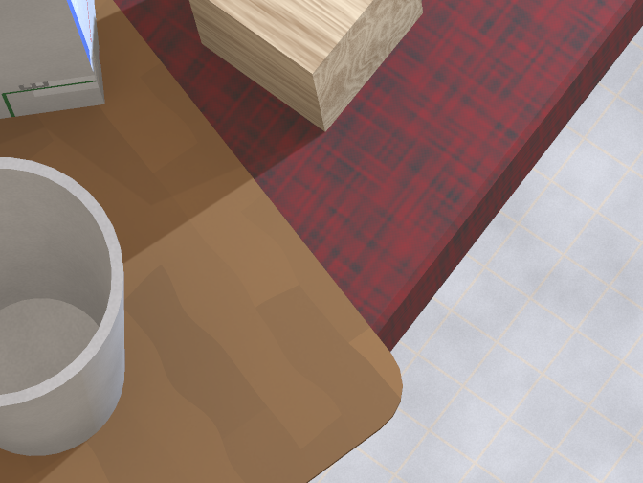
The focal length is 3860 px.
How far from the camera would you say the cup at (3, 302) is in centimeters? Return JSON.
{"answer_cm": 103.3}
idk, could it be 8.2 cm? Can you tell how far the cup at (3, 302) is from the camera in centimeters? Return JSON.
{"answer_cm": 103.3}
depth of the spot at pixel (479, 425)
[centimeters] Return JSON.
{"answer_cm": 194.3}
